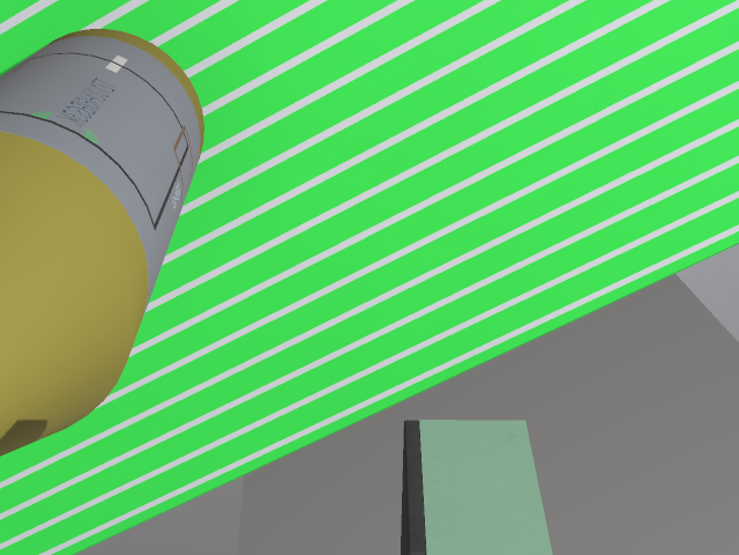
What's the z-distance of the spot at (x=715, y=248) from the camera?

approximately 35 cm

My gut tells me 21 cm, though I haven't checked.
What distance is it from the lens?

approximately 35 cm

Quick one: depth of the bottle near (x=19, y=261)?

approximately 16 cm

